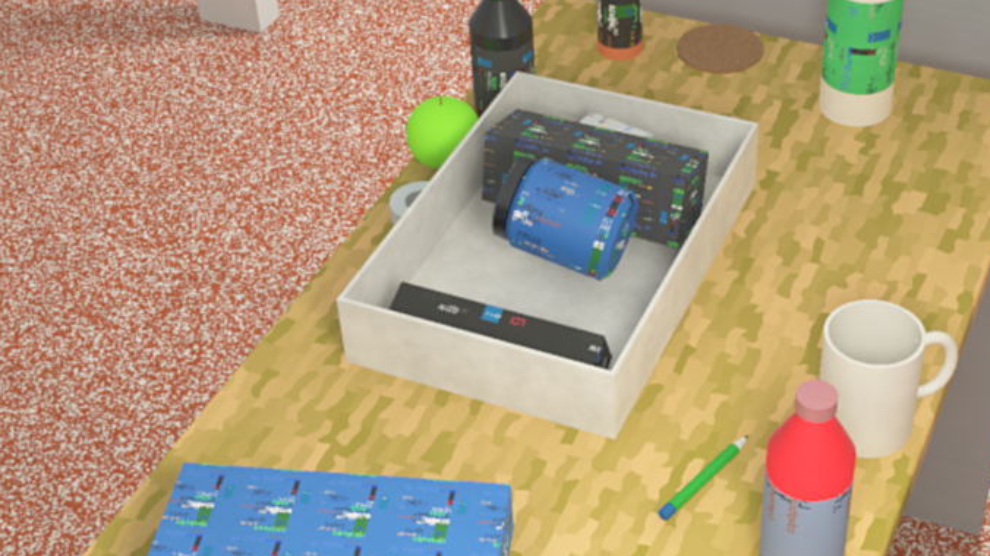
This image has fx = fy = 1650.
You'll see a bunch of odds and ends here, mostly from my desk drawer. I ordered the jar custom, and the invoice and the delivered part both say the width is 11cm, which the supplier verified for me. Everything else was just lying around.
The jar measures 11cm across.
